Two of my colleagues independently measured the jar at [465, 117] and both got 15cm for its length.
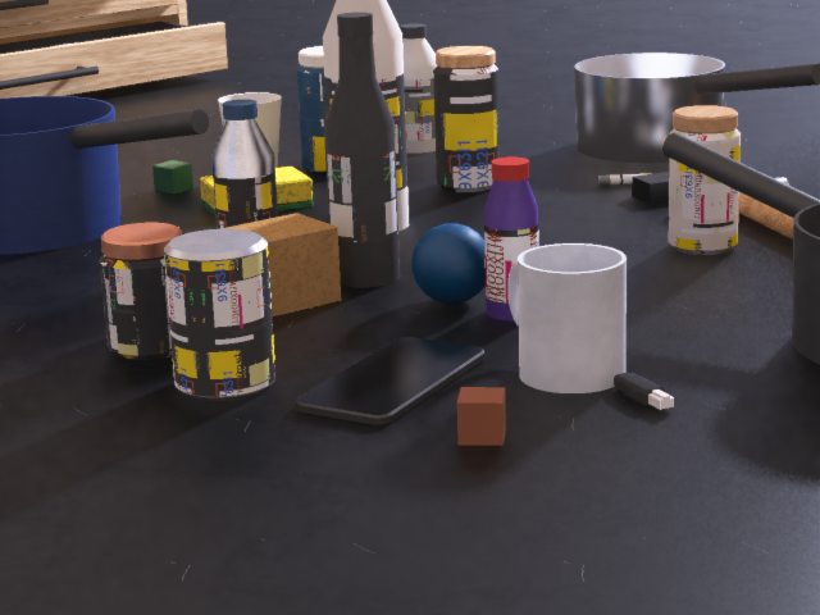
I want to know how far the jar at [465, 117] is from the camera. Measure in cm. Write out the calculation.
Real span = 15.0 cm (given)
Endpoints: (465, 46), (468, 191)
Span in the image = √((468 - 465)² + (191 - 46)²) = 145 px
Focal length ≈ 1710 px
Depth = focal length · real span / span in the image = 1710 · 15.0 / 145 = 176.9 cm
